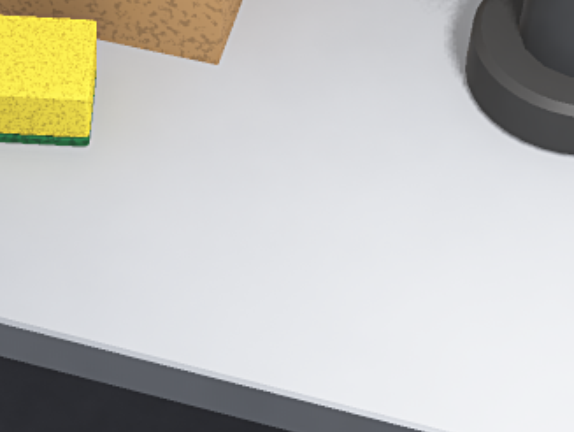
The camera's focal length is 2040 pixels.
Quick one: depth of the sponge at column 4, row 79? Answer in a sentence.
I'd say 99.8 cm.
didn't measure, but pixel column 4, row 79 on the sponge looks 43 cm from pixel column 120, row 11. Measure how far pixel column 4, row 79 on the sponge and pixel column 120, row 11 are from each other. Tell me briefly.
Close to 8.6 cm.
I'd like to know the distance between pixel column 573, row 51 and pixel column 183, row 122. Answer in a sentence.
They're about 19.9 cm apart.
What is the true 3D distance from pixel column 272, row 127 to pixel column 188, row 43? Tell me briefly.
6.6 cm
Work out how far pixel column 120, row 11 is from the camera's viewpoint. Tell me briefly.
Estimated at 105.4 cm.
